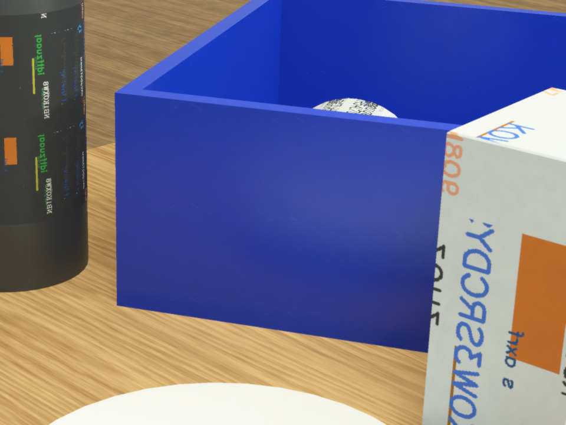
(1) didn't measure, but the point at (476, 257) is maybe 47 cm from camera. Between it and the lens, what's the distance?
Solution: Approx. 53 cm
